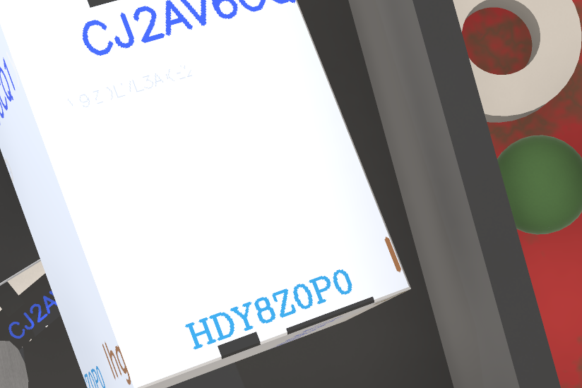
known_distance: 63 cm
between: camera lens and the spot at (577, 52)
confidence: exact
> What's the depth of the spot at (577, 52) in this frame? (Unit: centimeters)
63 cm.
